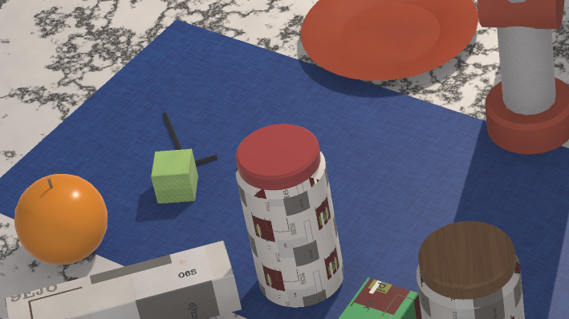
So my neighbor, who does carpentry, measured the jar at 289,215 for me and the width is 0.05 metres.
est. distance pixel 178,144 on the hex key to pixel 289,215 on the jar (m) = 0.2
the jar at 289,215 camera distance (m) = 1.02
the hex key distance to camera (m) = 1.2
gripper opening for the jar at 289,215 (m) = 0.05
